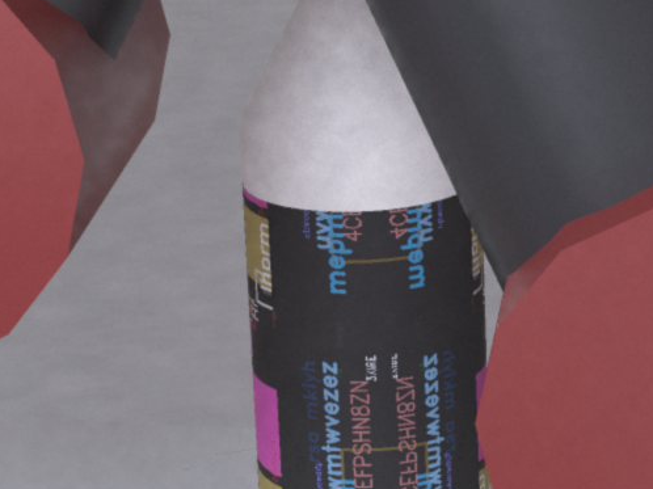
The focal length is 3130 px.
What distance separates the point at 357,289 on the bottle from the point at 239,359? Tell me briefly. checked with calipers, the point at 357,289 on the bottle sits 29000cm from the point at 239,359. About 223.4cm, going by the photo. Is 29000cm a typo?
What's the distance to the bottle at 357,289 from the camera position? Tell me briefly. That's 82.7cm.
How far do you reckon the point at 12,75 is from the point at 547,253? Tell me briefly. Around 12cm.
